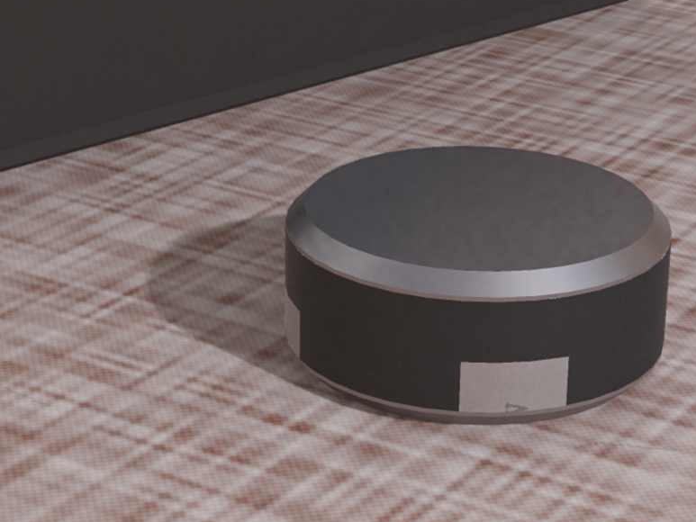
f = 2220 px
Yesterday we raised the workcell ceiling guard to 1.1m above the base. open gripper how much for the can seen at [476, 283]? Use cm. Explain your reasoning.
Distance from the camera ≈ 48.1 cm
Edge pixels: (285, 279), (667, 291)
Span in the image = sqrt((667 - 285)^2 + (291 - 279)^2) = 382 px
Real span = distance from the camera * span in the image / focal length = 48.1 * 382 / 2220 = 8.3 cm
